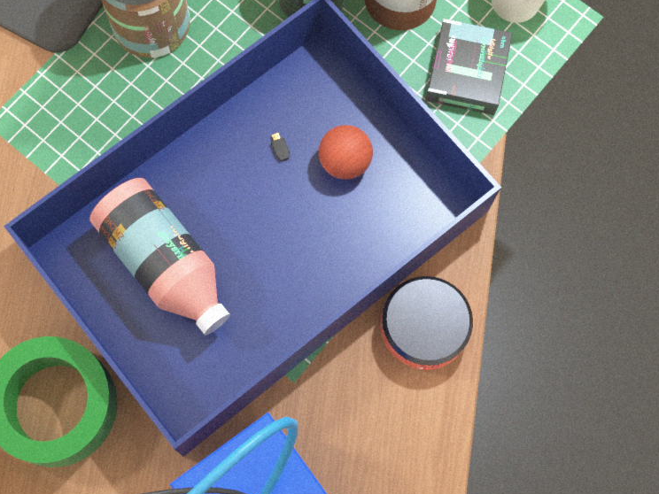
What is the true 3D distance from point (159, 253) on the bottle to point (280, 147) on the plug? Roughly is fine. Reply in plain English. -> About 18 centimetres, straight-line.
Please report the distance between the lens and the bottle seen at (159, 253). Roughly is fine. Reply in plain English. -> The depth is 100 centimetres.
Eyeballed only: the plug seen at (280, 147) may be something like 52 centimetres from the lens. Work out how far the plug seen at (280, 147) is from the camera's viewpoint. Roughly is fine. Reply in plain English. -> Roughly 109 centimetres from the viewpoint.
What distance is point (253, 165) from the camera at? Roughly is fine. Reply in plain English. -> I'd say 109 centimetres.
